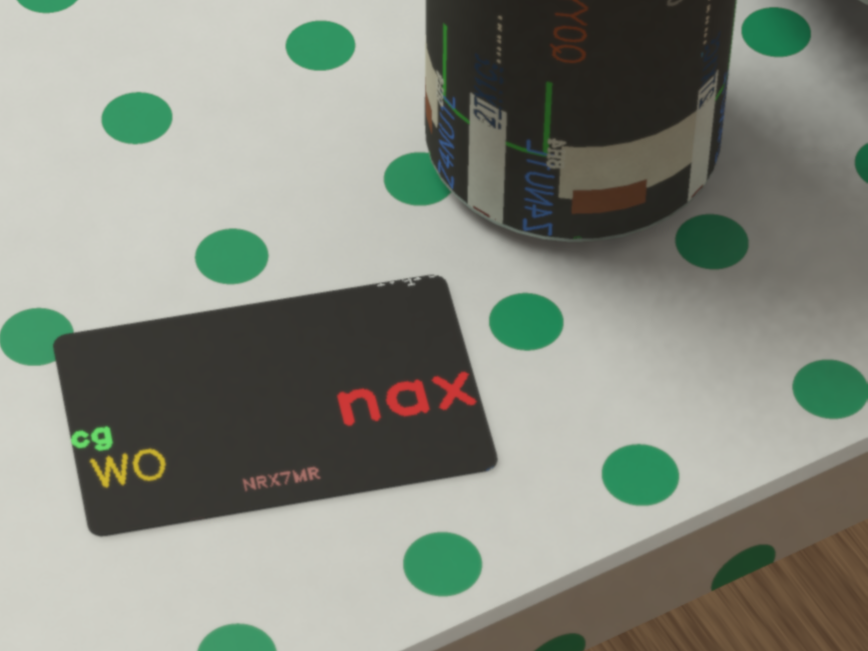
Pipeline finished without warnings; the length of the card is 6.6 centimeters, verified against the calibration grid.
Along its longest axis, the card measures 6.6 centimeters.
